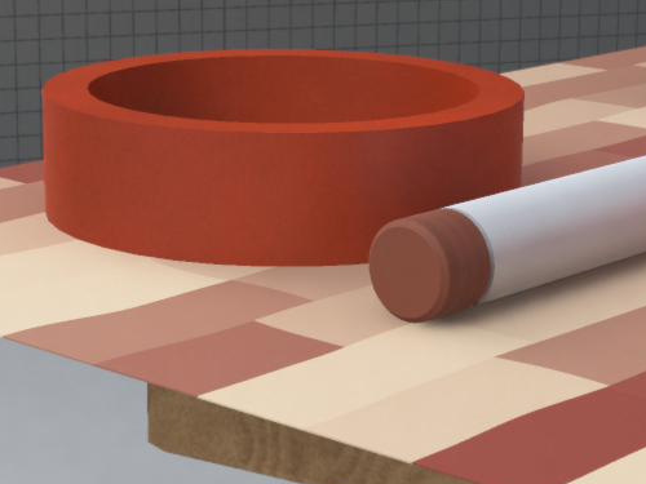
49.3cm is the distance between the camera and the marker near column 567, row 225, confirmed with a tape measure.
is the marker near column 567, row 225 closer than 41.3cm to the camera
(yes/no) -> No
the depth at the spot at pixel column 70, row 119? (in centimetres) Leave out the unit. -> 53.8
